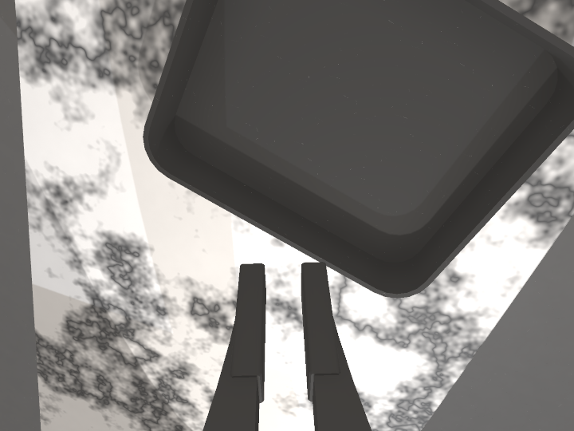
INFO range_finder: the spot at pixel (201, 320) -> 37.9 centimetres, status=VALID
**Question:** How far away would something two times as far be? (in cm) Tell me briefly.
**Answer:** Going by the figure you gave, it's 75.8 centimetres.

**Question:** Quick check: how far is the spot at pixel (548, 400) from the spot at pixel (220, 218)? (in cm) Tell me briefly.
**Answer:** It comes to 106.9 centimetres.

